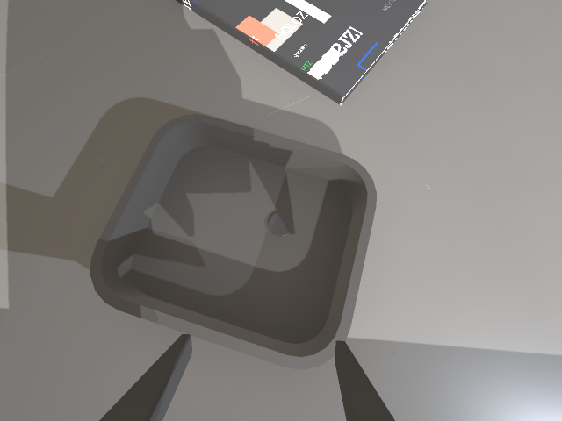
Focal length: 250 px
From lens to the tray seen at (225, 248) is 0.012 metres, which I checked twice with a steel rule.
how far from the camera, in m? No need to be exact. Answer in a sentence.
I think there's been a mix-up: it looks like 0.18 metres, not 0.012 metres.
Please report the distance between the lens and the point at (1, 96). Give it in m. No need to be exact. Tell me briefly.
About 0.22 metres.
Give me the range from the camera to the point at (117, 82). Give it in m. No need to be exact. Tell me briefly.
Roughly 0.23 metres from the viewpoint.
